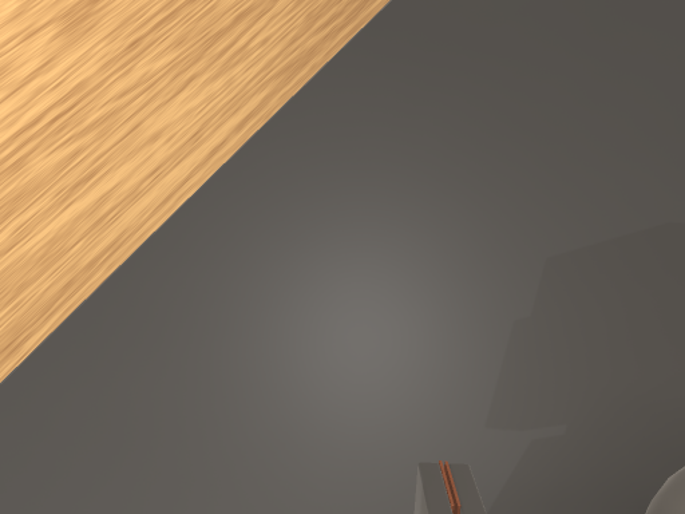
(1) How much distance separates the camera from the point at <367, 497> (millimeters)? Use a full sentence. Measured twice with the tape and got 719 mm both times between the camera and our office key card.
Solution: In camera coordinates, the point at <367, 497> has a depth of 196 mm.
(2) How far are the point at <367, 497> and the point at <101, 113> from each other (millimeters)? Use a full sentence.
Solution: As the crow flies, the point at <367, 497> to the point at <101, 113> is 558 mm.
